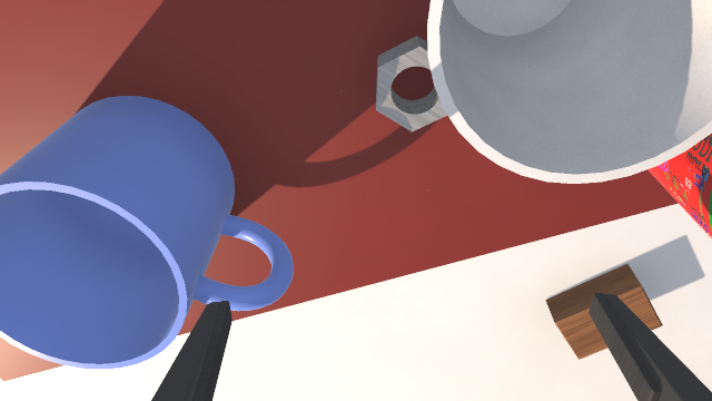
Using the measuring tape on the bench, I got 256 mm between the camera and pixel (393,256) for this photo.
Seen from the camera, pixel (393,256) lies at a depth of 256 mm.
